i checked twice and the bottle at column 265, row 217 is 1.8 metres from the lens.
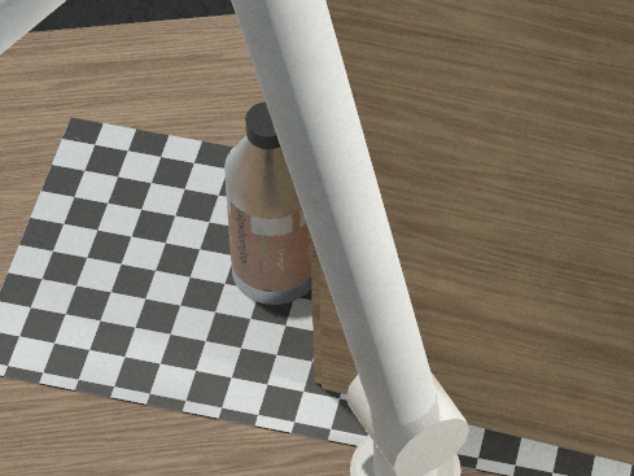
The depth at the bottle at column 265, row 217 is 1.8 metres.
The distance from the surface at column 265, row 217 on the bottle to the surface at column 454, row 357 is 0.2 metres.
